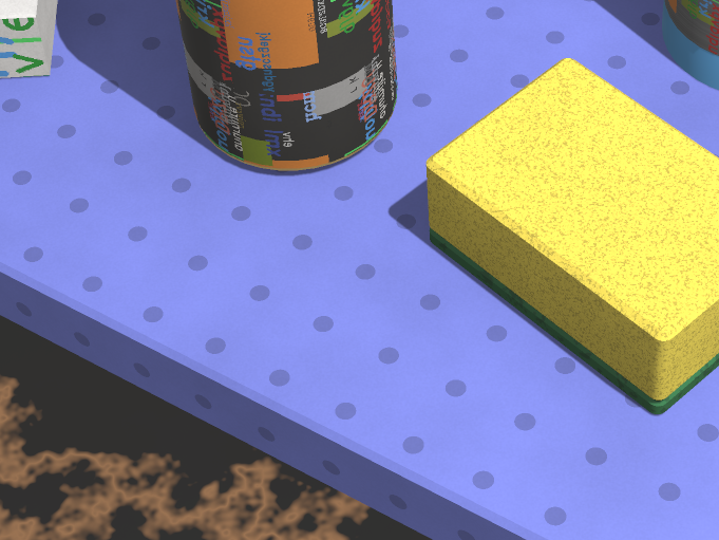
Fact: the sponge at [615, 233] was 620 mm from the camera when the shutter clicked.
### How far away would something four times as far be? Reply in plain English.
That would be 2480 mm.

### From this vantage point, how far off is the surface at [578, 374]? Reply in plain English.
Along the camera's viewing axis, the surface at [578, 374] is 636 mm out.

